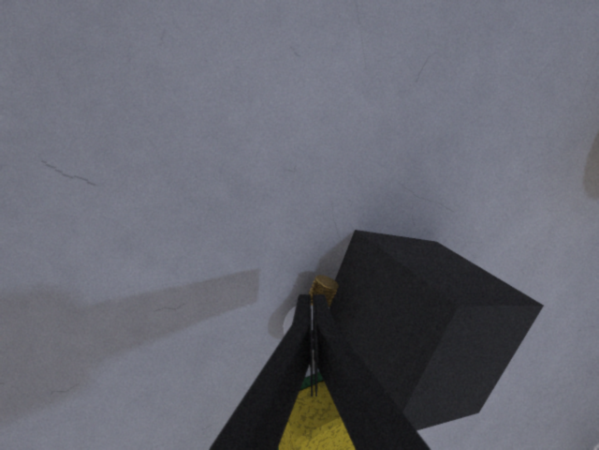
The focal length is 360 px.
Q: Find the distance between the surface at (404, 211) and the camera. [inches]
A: 7.5 in
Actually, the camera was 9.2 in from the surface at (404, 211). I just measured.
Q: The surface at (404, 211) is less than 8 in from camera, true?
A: no
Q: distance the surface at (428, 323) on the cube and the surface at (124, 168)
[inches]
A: 5.9 in
